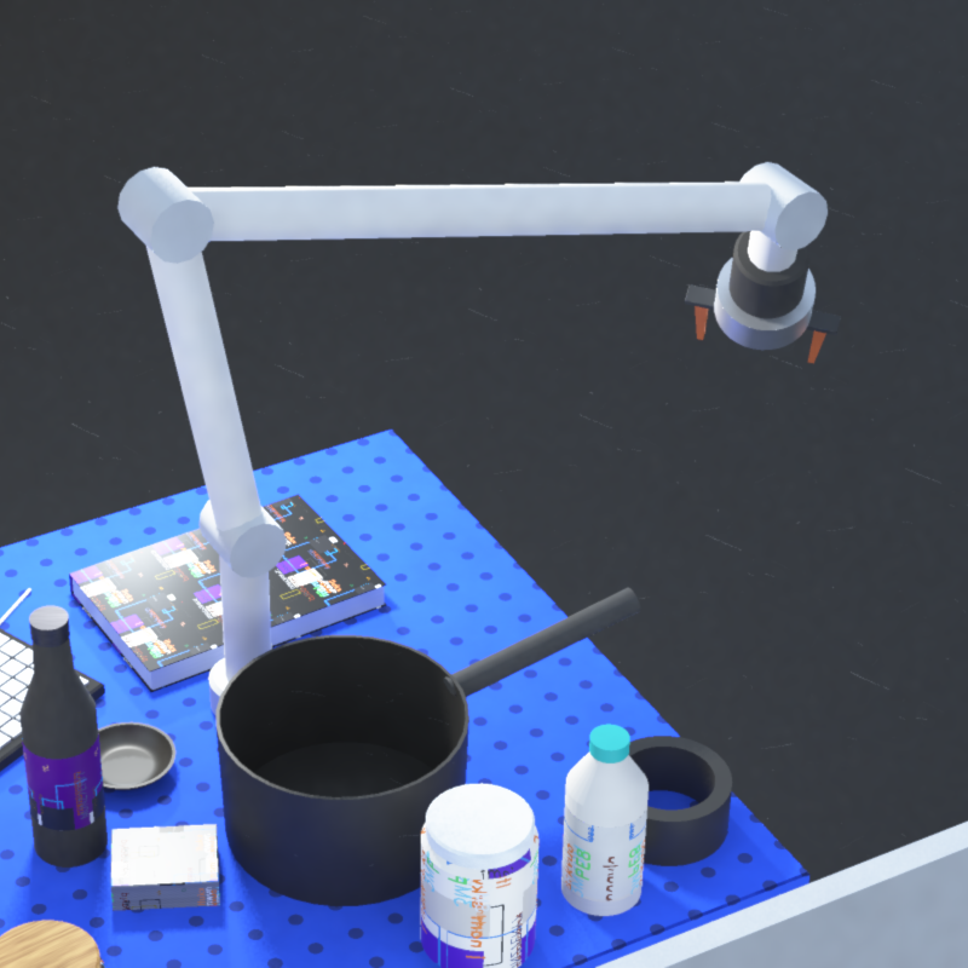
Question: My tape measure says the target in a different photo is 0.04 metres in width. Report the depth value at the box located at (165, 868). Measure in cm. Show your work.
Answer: True size ≈ 8.3 cm
Endpoints: (112, 870), (218, 864)
Apparent size = √((218 − 112)² + (870 − 864)²) = 106 px
Focal length ≈ 2680 px
Distance = focal length × true size / apparent size = 2680 × 8.3 / 106 = 209.8 cm
